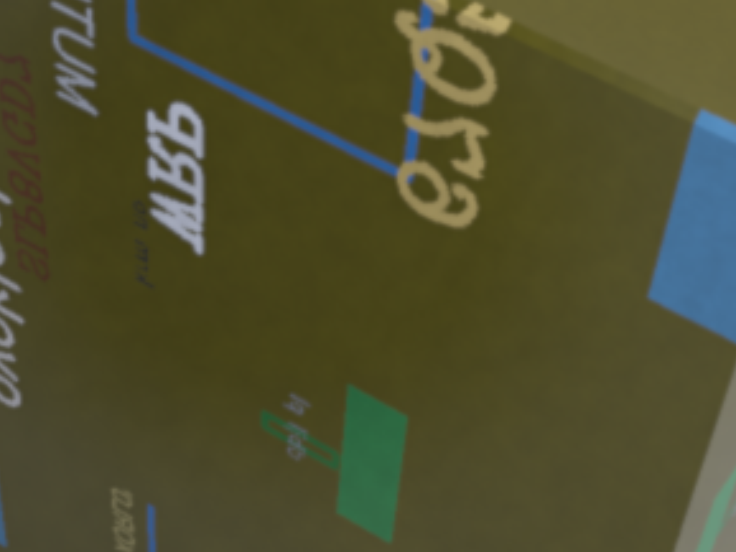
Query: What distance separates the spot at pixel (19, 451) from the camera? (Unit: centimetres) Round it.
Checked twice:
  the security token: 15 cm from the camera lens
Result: Approx. 21 cm.
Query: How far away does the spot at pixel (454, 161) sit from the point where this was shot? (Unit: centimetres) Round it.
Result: Approx. 13 cm.
